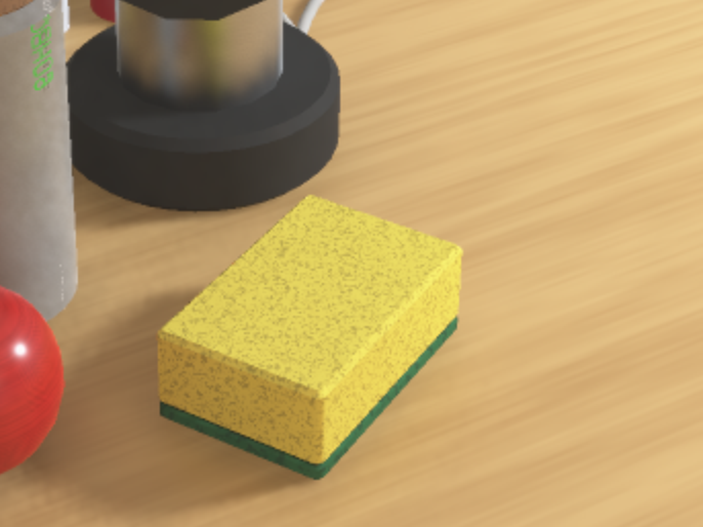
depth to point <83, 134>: 0.837 metres
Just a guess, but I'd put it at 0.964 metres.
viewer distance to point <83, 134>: 0.837 metres
